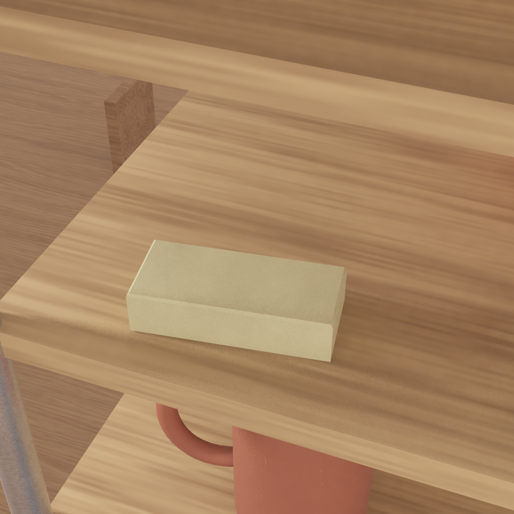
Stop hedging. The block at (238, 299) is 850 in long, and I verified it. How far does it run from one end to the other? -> 850 in can't be right. It looks like about 3 in.
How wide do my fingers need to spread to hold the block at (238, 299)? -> It measures about 1.4 in.
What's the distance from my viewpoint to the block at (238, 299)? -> 12.6 in from the camera.
